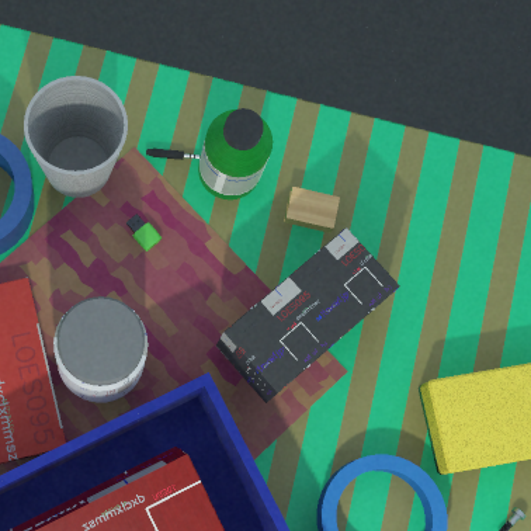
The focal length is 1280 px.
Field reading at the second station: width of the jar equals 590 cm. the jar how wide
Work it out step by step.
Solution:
590 cm can't be right, so I'll go by the picture.
Distance ≈ 94.9 cm
Edge pixels: (54, 349), (146, 349)
Size in the image = 146 − 54 = 92 px
Actual size = distance × size in the image ÷ focal length = 94.9 × 92 ÷ 1280 = 6.8 cm
